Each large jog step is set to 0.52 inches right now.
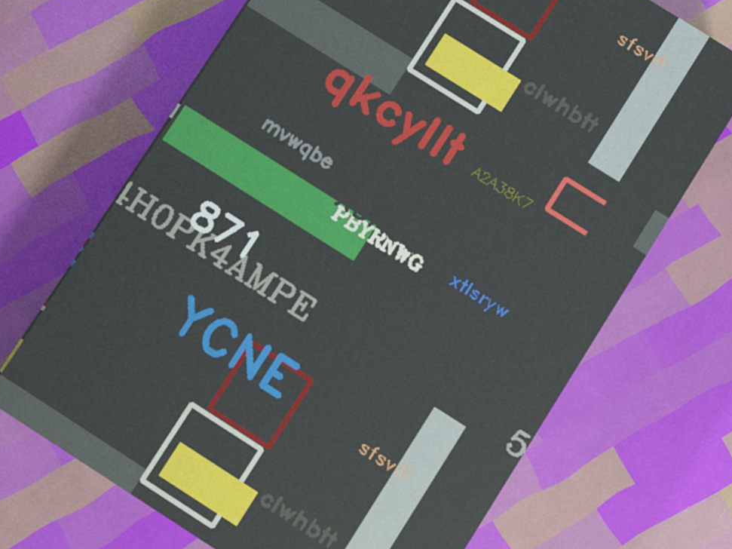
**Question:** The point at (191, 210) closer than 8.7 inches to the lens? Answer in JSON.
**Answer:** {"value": false}

